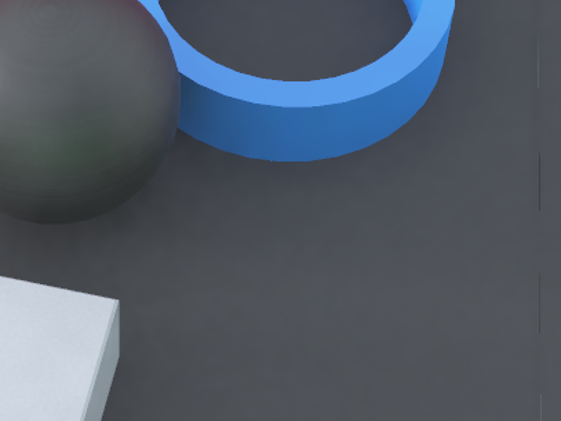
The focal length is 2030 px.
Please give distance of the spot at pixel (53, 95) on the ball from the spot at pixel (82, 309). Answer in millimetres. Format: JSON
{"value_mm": 53}

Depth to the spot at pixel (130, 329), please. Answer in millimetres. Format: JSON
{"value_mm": 530}

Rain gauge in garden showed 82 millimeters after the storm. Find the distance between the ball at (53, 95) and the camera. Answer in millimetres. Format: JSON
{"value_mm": 498}

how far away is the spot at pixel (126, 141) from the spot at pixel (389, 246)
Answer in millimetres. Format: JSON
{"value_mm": 85}

